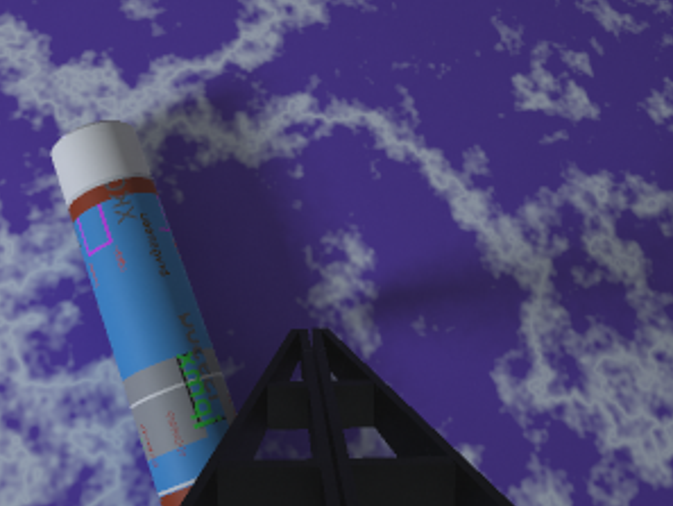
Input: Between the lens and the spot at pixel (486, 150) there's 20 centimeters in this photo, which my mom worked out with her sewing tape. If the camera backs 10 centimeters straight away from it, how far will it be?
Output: 30 centimeters.
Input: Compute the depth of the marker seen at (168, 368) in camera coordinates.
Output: Roughly 14.4 centimeters.
